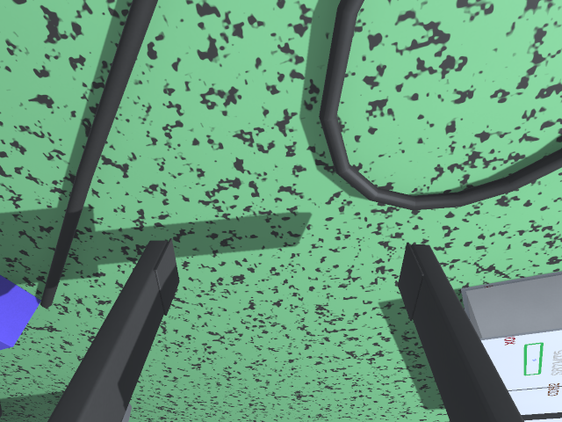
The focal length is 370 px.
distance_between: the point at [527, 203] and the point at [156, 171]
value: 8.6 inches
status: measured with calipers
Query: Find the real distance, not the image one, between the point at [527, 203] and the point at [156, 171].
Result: 8.6 inches.
